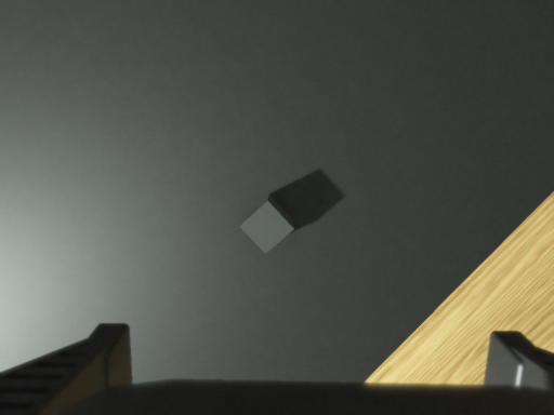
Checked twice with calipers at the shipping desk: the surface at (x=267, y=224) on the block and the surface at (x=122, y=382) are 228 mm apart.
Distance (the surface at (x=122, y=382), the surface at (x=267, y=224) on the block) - 228 mm
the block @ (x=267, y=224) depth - 333 mm
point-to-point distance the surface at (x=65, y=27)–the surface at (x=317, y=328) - 303 mm
